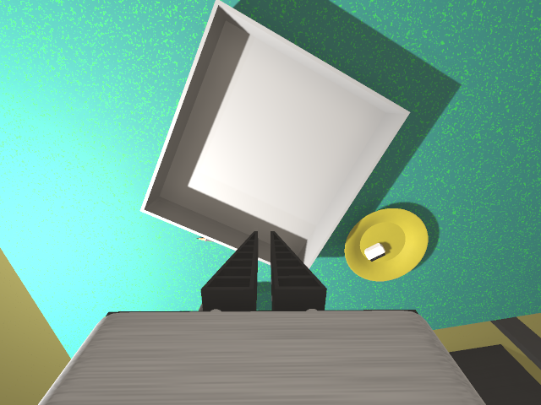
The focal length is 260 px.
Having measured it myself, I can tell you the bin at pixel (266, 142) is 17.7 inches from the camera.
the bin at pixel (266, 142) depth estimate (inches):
17.7
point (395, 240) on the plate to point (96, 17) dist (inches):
24.4
